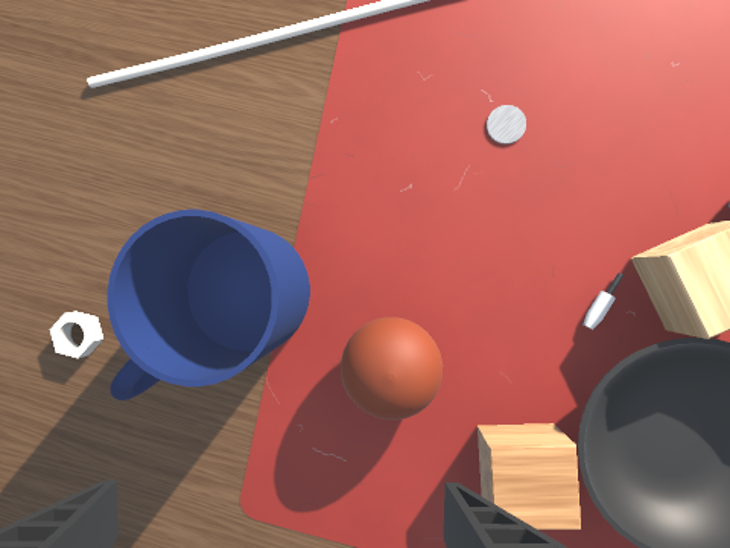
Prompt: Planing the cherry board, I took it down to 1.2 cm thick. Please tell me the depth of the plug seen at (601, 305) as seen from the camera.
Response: Approx. 34 cm

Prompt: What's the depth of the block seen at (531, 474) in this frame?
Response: Approx. 30.7 cm

